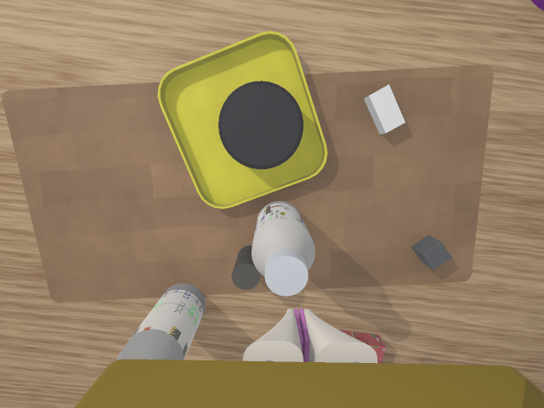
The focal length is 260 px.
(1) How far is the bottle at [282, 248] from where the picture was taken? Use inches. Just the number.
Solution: 7.5
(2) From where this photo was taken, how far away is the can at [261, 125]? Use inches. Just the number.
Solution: 9.9
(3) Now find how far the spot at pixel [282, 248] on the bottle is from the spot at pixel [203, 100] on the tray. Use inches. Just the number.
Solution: 7.5
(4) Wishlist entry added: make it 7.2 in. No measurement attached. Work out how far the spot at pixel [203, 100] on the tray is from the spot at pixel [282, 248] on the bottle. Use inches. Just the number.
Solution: 7.5
